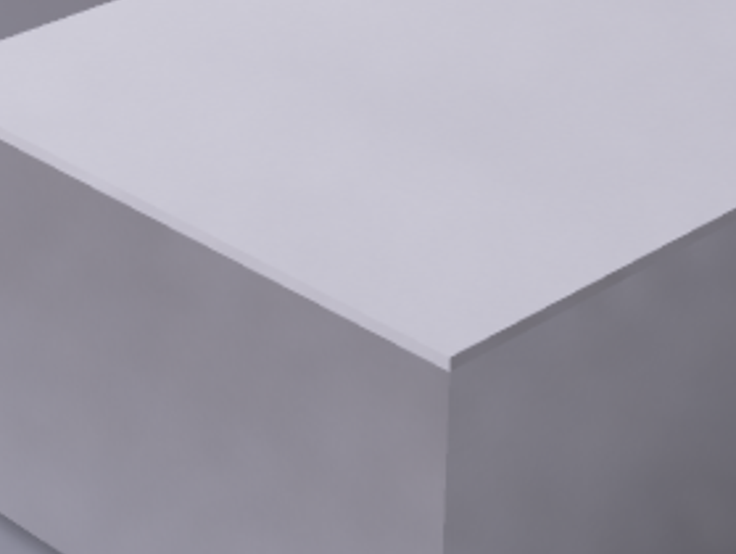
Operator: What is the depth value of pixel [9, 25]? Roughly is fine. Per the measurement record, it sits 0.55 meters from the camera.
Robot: 0.55 meters
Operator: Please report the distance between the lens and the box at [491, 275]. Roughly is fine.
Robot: 0.32 meters
